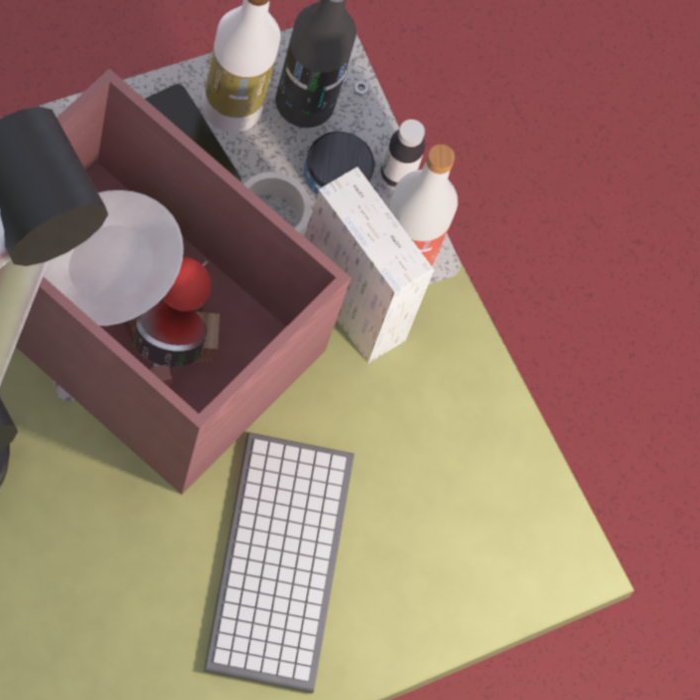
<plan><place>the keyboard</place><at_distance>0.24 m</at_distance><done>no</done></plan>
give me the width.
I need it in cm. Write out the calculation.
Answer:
Depth ≈ 379.7 cm
Endpoints: (226, 552), (333, 572)
Apparent size = √((333 - 226)² + (572 - 552)²) = 109 px
Focal length ≈ 3240 px
Real size = depth · apparent size / focal length = 379.7 · 109 / 3240 = 12.8 cm
